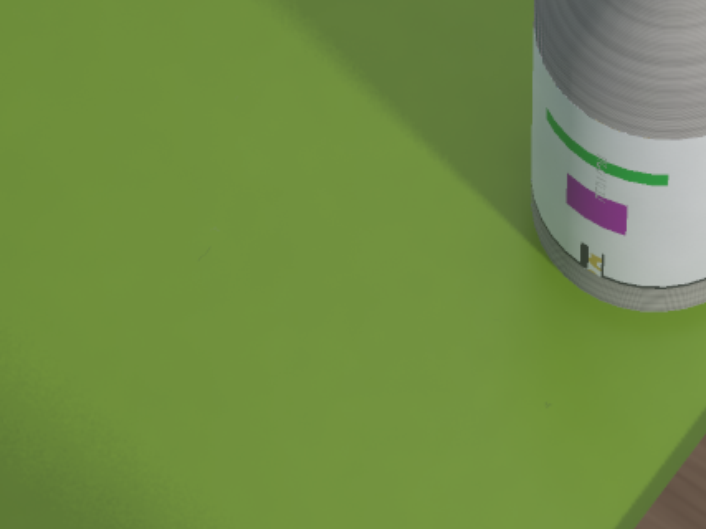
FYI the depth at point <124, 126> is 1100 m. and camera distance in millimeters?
Roughly 1097 mm. The 1100 m figure must have the wrong number or unit.
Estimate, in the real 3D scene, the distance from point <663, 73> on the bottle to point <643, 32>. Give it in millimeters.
roughly 12 mm
